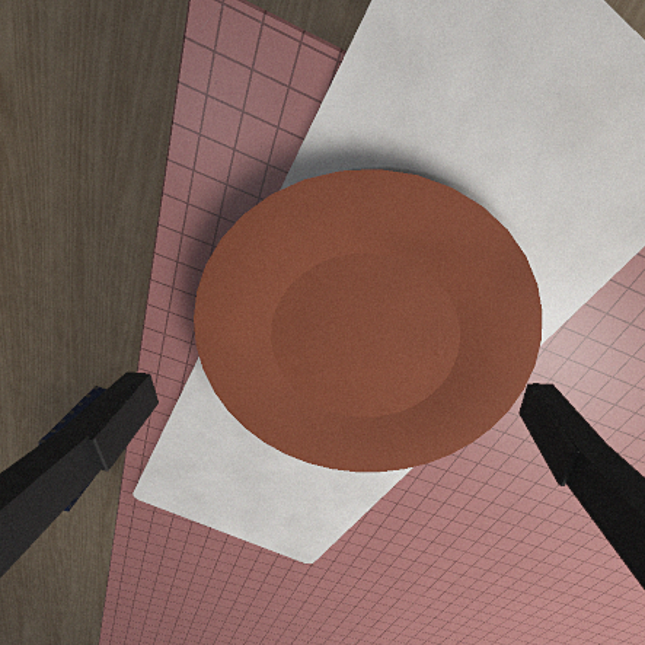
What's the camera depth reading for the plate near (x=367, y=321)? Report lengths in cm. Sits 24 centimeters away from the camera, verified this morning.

24

